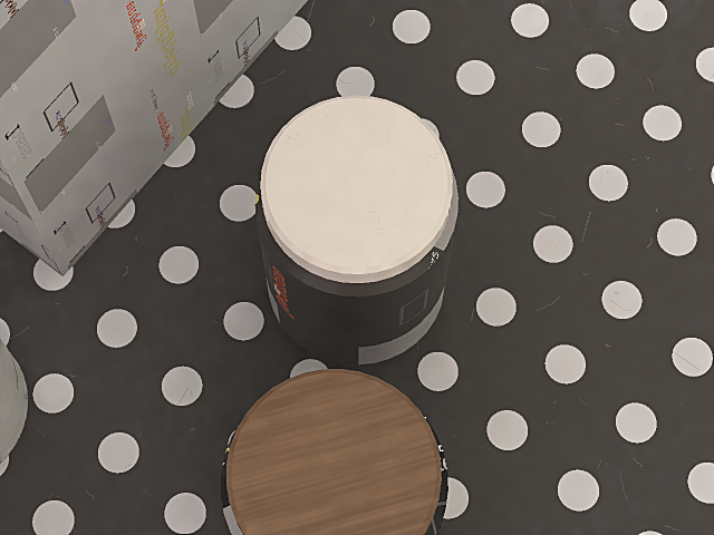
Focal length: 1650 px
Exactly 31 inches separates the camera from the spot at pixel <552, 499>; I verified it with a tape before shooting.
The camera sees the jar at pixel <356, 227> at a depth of 27 inches.
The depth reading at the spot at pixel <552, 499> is 31 inches.
